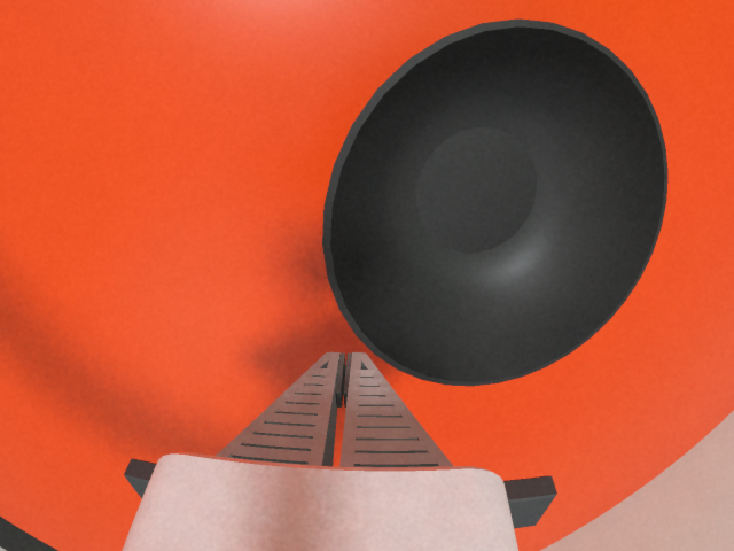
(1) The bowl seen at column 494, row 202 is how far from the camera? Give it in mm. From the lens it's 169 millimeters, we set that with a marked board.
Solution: The camera is 169 millimeters from the bowl seen at column 494, row 202.
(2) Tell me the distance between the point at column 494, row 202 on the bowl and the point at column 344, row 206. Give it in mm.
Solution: It comes to 76 millimeters.
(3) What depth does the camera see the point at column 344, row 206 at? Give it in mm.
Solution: The depth is 129 millimeters.
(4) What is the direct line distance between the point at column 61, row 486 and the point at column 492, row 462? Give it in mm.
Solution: I get 353 millimeters.
